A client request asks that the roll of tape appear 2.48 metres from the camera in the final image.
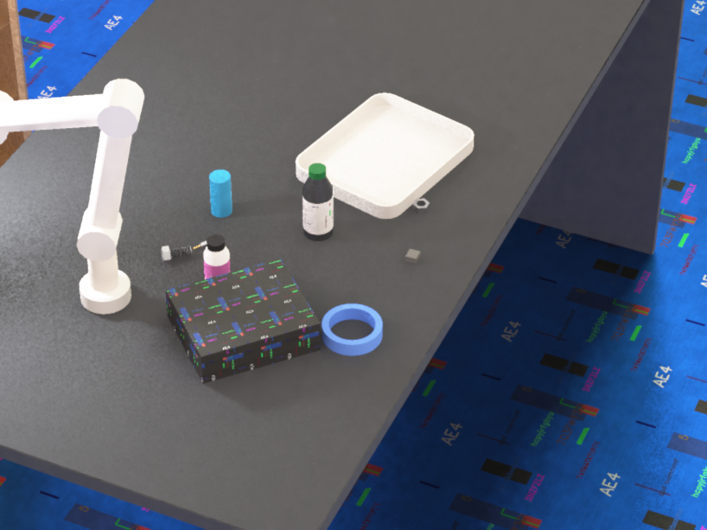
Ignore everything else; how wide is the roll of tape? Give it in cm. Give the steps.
Depth ≈ 346.4 cm
Edges: (321, 329), (382, 329)
Size in pixels = 382 - 321 = 61 px
Focal length ≈ 2150 px
Physical size = depth · size in pixels / focal length = 346.4 · 61 / 2150 = 9.8 cm
